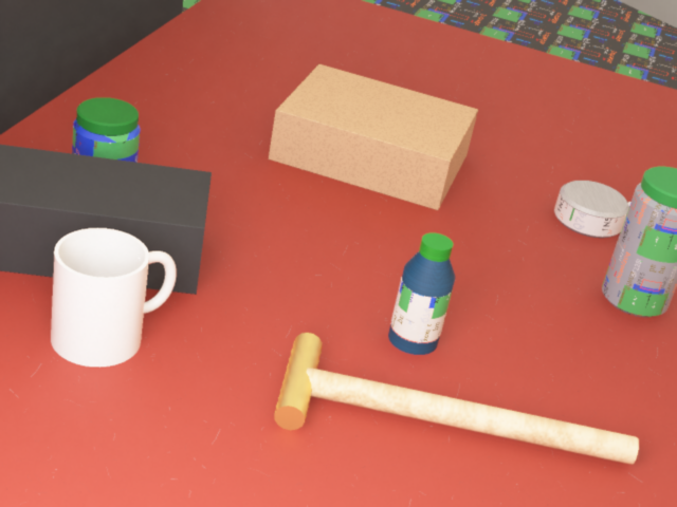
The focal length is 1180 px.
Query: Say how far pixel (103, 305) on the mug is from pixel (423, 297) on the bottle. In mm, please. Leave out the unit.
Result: 299
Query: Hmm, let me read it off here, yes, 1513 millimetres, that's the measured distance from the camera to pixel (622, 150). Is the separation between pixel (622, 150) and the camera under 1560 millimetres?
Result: Yes.
